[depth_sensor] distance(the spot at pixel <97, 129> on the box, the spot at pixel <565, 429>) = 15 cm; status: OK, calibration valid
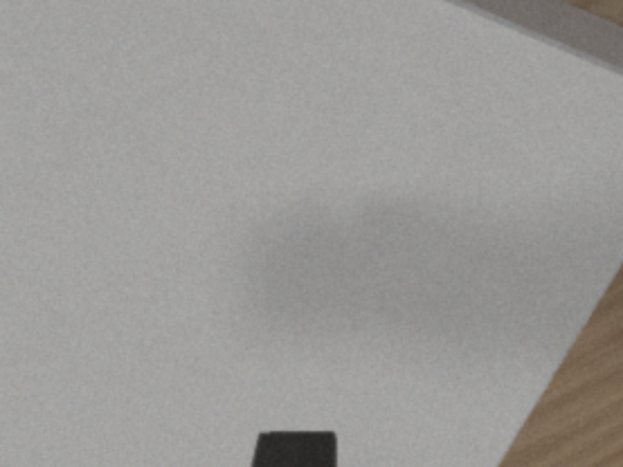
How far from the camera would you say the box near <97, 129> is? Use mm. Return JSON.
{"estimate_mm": 187}
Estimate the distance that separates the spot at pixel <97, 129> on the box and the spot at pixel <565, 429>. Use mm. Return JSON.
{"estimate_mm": 150}
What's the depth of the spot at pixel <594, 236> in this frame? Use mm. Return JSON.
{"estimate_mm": 192}
